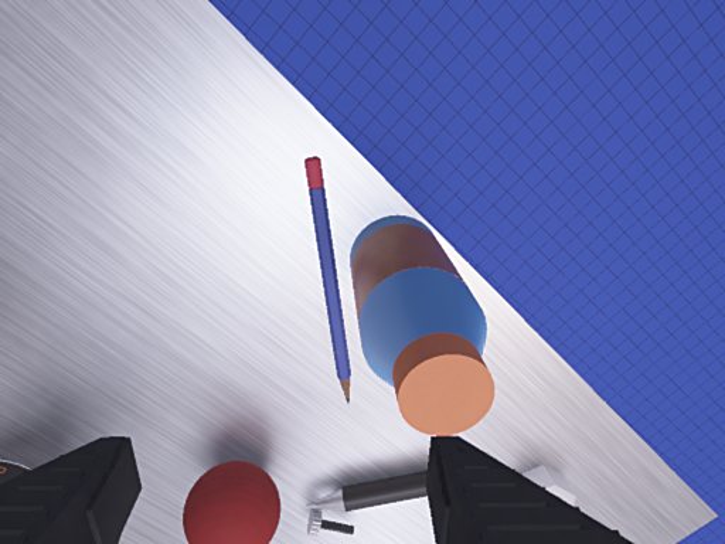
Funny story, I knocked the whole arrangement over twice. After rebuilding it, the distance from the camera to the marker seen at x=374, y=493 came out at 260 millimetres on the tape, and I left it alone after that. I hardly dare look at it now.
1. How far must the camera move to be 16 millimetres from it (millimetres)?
Going by the figure you gave, it's 244 millimetres.
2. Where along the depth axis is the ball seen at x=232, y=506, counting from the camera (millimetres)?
The depth is 222 millimetres.
